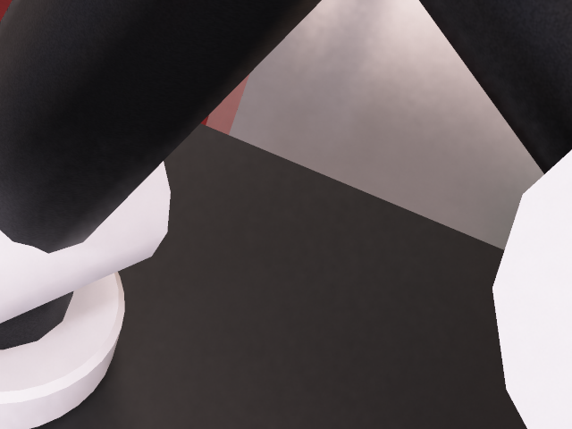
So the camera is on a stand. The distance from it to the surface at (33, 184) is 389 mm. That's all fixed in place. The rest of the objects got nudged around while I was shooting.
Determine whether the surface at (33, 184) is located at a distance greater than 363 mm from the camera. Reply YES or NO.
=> YES
